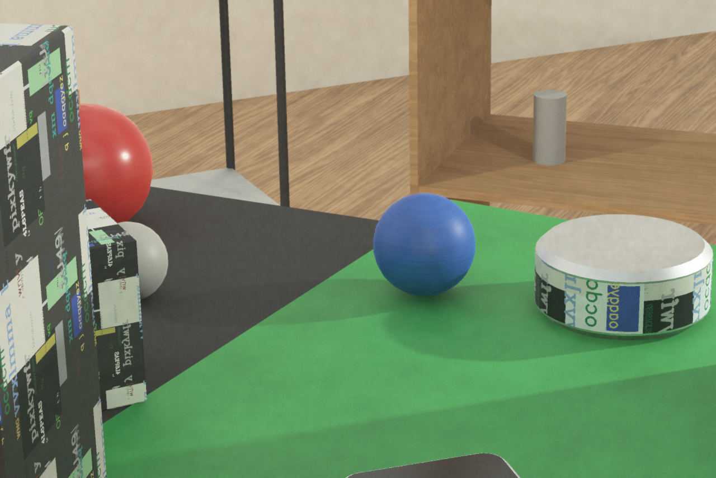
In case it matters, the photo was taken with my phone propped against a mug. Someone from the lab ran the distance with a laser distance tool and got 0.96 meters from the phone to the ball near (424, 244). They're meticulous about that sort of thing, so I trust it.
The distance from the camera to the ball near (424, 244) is 0.96 meters.
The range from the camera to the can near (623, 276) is 0.918 meters.
